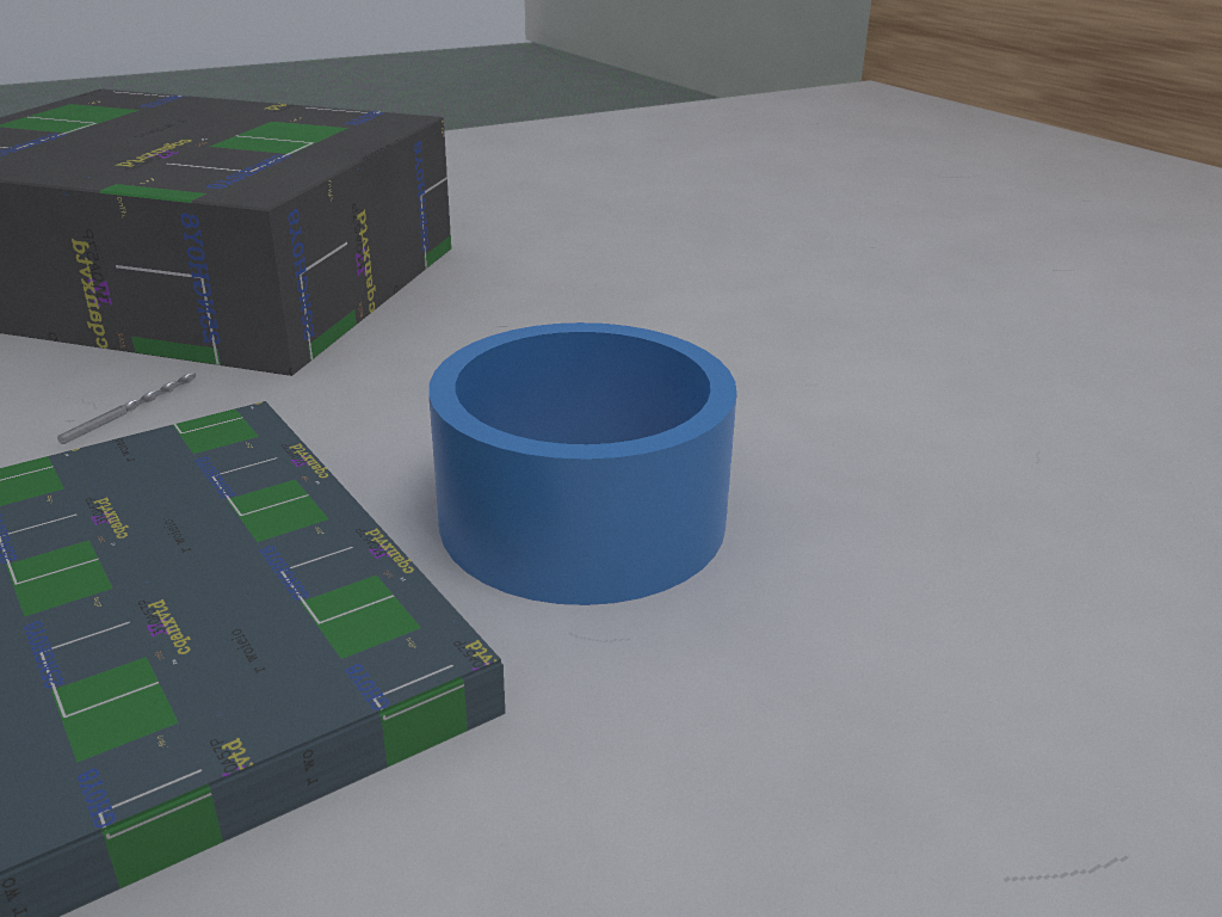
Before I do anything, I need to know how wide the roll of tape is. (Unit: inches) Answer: 3.4 inches
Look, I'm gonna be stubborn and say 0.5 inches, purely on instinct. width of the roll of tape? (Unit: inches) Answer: 3.4 inches
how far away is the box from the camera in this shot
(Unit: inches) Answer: 16 inches
